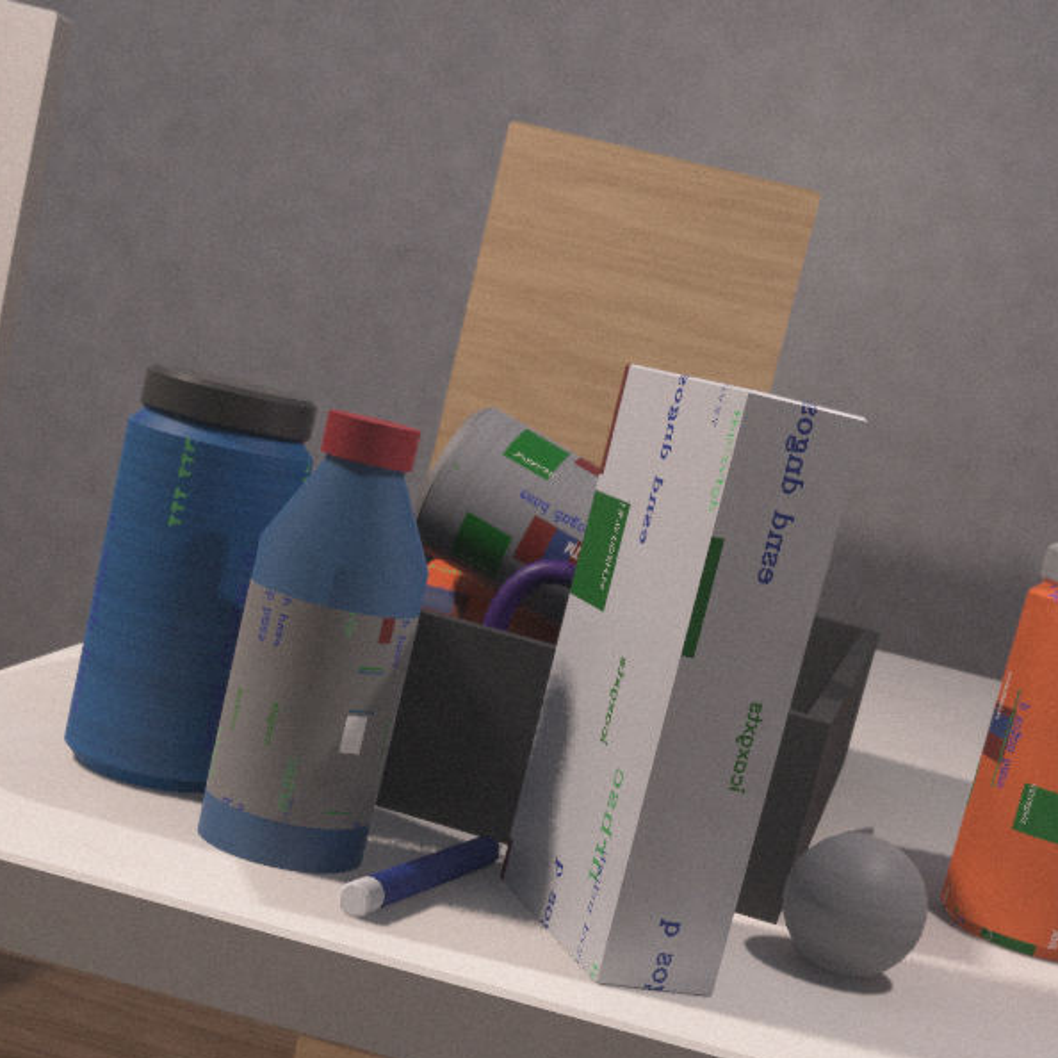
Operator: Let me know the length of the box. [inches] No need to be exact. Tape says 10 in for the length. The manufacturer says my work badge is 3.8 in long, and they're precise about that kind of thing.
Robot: 10 in
